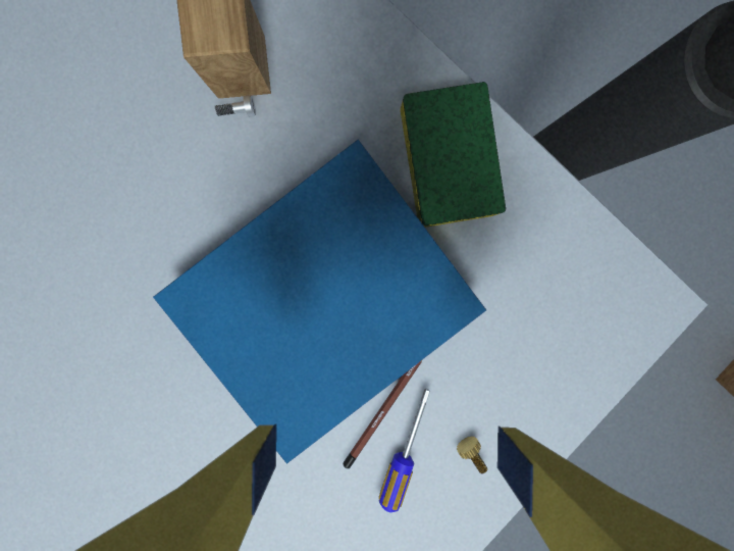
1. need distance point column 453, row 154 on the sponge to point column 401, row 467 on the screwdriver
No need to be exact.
Roughly 24 centimeters.
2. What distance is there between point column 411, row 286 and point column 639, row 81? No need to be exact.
Roughly 29 centimeters.
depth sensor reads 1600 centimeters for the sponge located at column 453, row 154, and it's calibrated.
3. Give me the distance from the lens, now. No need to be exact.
I think there's been a mix-up: it looks like 28 centimeters, not 1600 centimeters.
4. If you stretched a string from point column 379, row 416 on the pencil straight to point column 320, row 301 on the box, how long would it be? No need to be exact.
Roughly 11 centimeters.
